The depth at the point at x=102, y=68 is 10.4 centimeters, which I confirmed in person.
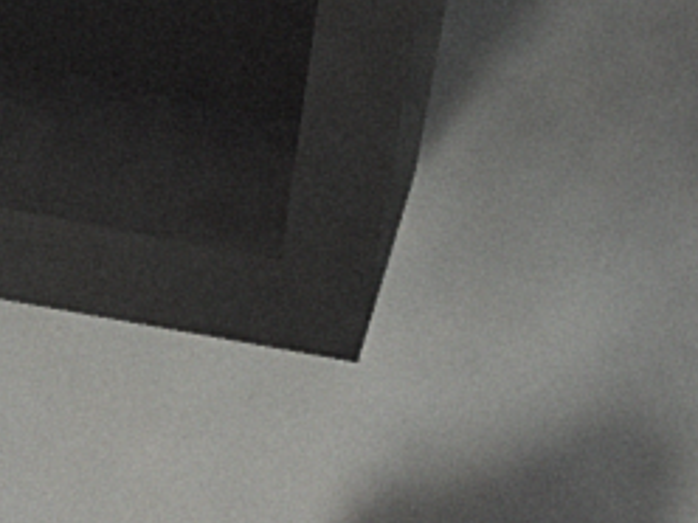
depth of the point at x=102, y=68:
10.4 centimeters
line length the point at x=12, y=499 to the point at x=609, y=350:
8.5 centimeters
